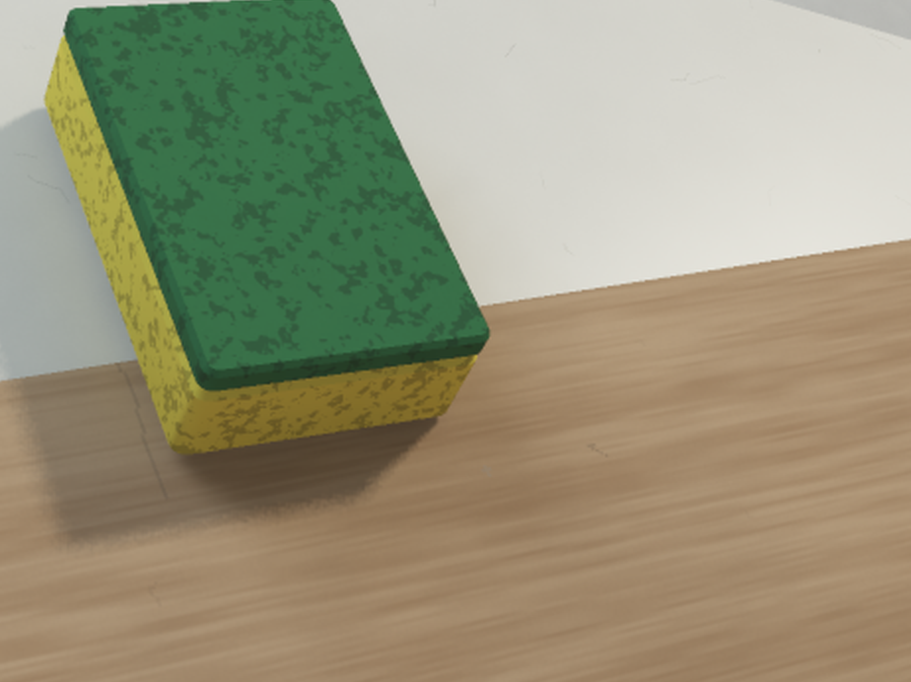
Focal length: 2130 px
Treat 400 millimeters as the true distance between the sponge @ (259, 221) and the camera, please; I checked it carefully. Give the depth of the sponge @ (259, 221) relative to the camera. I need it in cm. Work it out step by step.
Distance ~ 40.0 cm (given)
No estimate is needed, so the answer is 40.0 cm.
